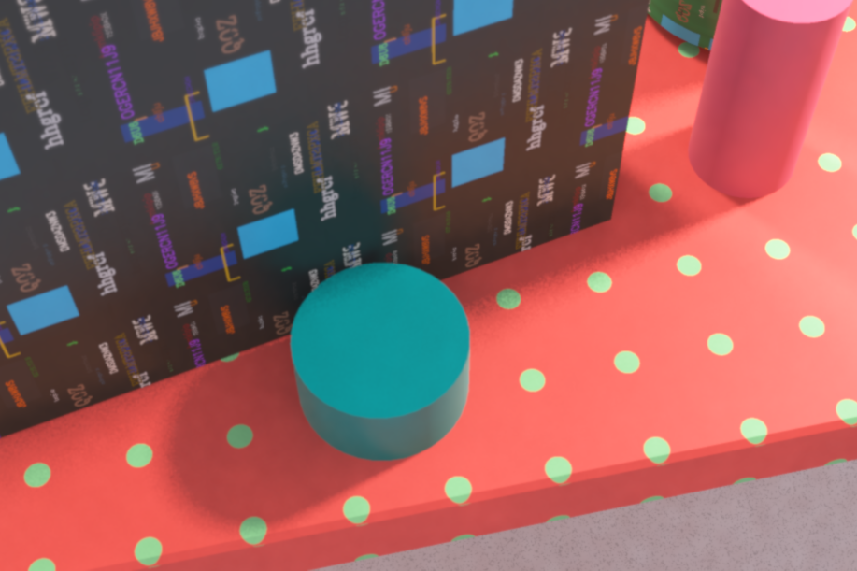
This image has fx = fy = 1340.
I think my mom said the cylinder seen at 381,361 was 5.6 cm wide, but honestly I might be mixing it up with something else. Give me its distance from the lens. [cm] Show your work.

Real size ≈ 5.0 cm
Endpoints: (292, 361), (469, 361)
Apparent size = 469 − 292 = 177 px
Depth = focal length × real size ÷ apparent size = 1340 × 5.0 ÷ 177 = 37.9 cm
